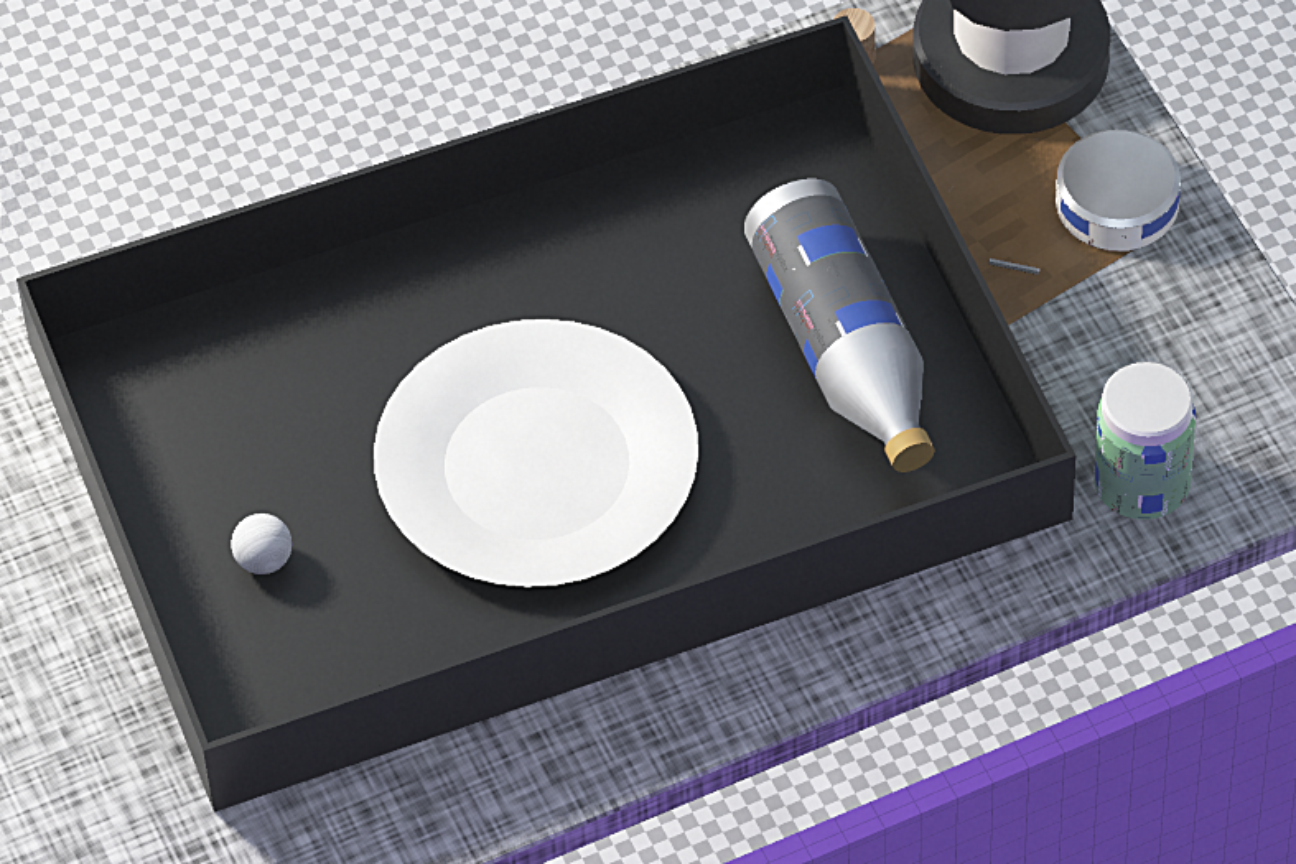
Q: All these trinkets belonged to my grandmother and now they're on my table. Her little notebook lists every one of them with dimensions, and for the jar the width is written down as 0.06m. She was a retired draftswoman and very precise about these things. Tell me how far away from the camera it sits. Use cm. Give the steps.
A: Real size = 6.0 cm (as stated)
Edges: (1097, 438), (1193, 443)
Size in the image = sqrt((1193 - 1097)**2 + (443 - 438)**2) = 96 px
Focal length ~ 5800 px
Distance = focal length * real size / size in the image = 5800 * 6.0 / 96 = 362.5 cm
